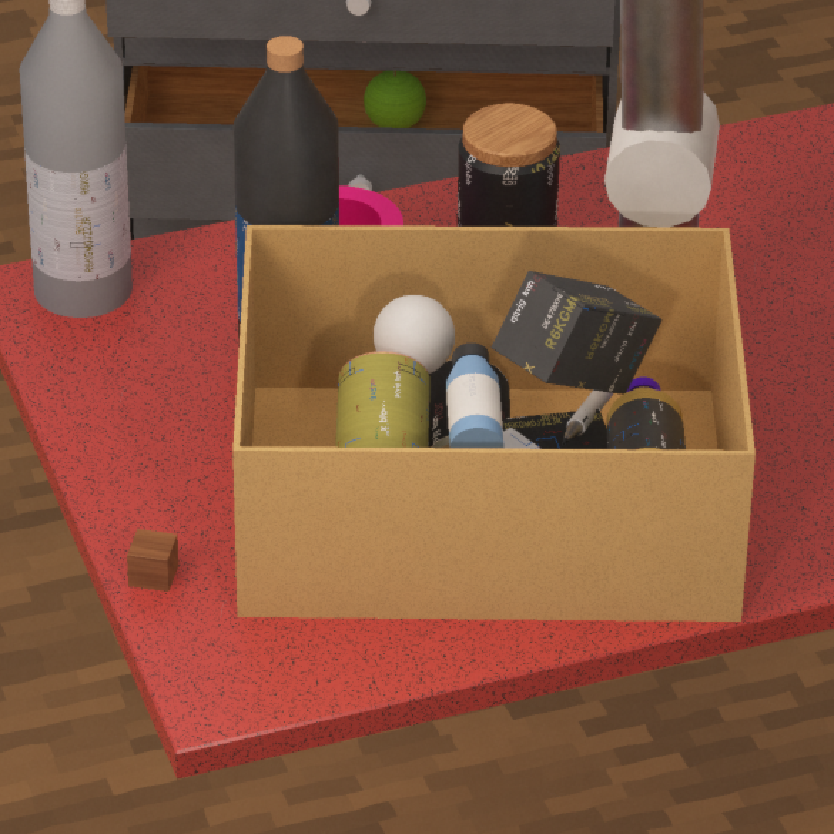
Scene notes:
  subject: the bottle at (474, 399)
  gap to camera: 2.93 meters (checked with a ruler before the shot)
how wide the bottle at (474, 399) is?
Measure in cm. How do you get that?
Distance from the camera ≈ 293.0 cm (as stated)
Endpoints: (446, 398), (499, 394)
Size in pixels = √((499 - 446)² + (398 - 394)²) = 53 px
Focal length ≈ 3720 px
Actual size = distance from the camera · size in pixels / focal length = 293.0 · 53 / 3720 = 4.2 cm
